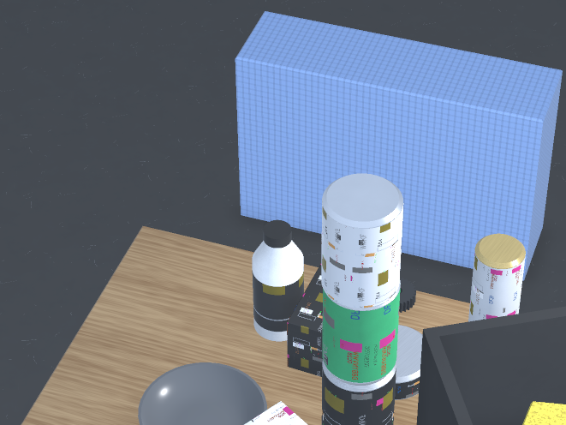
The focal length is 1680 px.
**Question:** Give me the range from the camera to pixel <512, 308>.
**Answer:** It's 5.8 feet away.

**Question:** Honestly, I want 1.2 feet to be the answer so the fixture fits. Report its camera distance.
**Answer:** About 5.8 feet from the camera.

